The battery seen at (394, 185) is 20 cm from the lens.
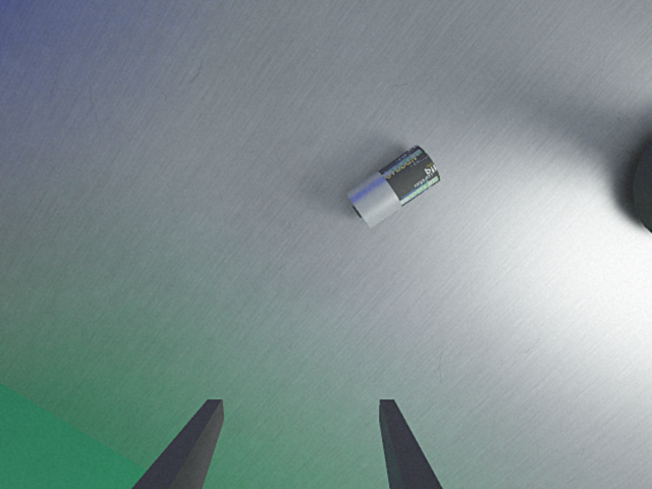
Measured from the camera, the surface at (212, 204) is 23.1 cm away.
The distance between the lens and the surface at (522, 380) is 26.2 cm.
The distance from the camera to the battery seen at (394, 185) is 20 cm.
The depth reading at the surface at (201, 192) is 22.9 cm.
